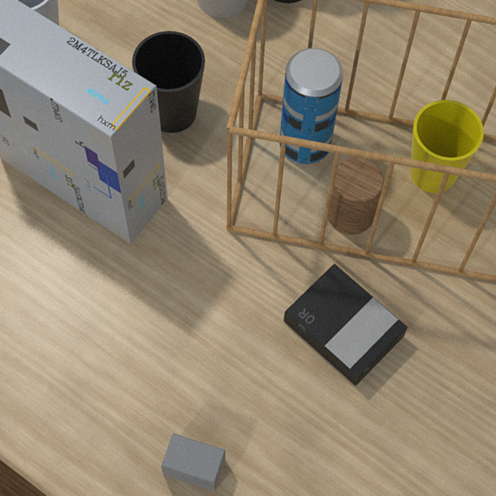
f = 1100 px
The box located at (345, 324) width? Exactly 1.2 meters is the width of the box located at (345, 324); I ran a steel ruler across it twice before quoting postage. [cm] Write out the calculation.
1.2 meters can't be right, so I'll go by the picture.
Depth ≈ 101.6 cm
Endpoints: (307, 289), (383, 357)
Size in pixels = √((383 − 307)² + (357 − 289)²) = 102 px
True size = depth × size in pixels ÷ focal length = 101.6 × 102 ÷ 1100 = 9.4 cm
